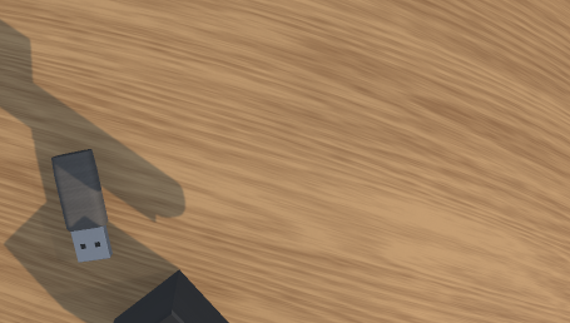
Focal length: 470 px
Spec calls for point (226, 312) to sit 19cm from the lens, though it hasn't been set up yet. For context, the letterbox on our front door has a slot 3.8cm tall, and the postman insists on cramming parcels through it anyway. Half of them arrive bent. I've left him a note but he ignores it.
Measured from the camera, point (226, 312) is 16cm away.
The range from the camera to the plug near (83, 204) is 14cm.
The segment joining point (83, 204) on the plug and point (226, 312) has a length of 7cm.
